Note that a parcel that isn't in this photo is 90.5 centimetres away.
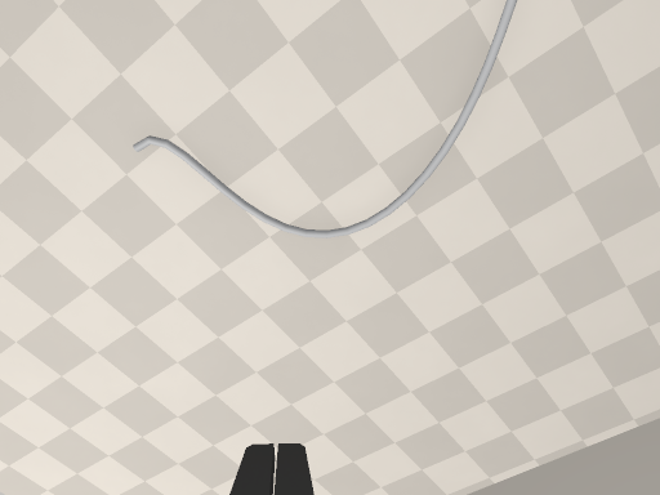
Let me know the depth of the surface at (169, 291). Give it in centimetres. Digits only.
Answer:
46.6
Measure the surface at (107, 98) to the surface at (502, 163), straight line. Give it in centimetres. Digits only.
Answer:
29.5
